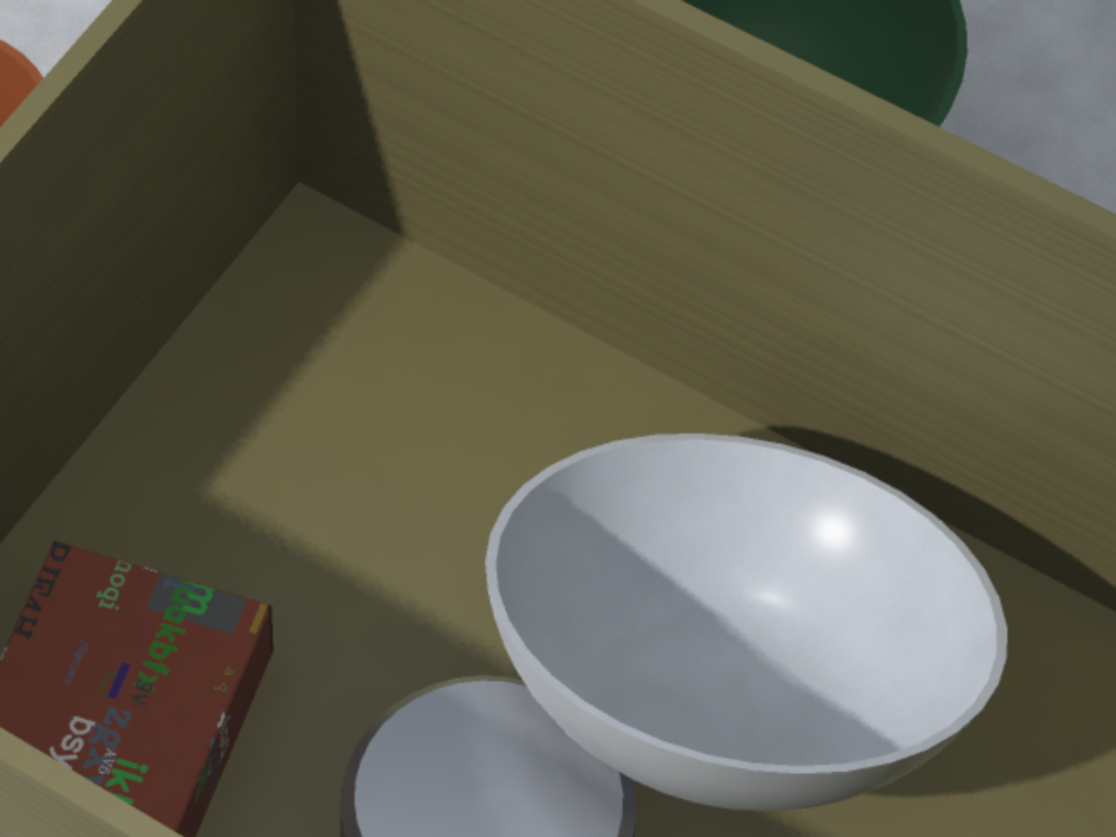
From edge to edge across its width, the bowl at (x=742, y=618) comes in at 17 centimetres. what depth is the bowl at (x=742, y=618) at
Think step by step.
Real size ≈ 17.0 cm, as given
Endpoints: (487, 577), (1001, 671)
Size in pixels = √((1001 − 487)² + (671 − 577)²) = 523 px
Focal length ≈ 3750 px
Distance = focal length × real size / size in pixels = 3750 × 17.0 / 523 = 121.9 cm
